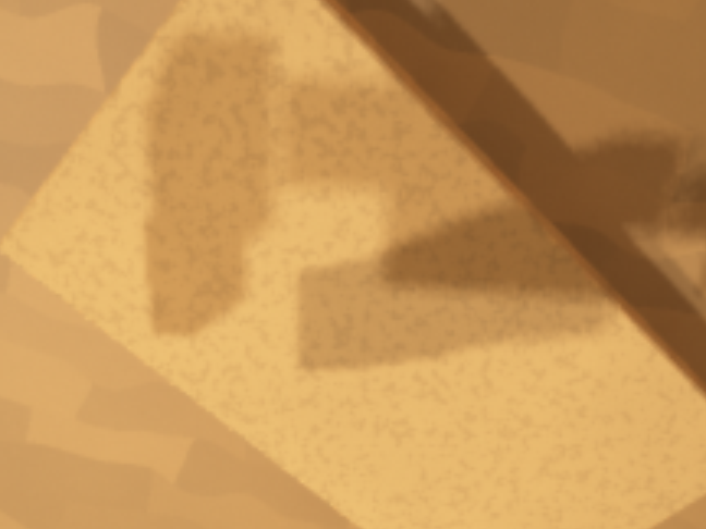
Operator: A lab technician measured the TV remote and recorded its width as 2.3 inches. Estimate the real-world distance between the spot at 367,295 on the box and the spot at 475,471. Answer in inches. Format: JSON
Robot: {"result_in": 2.1}
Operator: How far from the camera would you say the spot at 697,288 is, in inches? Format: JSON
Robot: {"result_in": 7.5}
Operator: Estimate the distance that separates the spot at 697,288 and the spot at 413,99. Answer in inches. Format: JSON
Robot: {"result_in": 3.7}
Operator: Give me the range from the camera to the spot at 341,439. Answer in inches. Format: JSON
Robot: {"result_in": 6.9}
